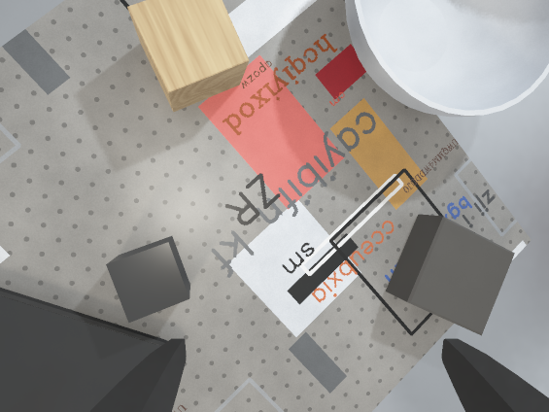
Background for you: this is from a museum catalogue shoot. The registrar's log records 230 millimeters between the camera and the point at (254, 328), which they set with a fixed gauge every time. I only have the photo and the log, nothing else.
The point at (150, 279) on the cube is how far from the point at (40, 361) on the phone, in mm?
77 millimeters
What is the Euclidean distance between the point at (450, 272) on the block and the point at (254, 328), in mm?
122 millimeters
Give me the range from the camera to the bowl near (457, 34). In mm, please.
247 millimeters
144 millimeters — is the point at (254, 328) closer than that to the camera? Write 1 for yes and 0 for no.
0
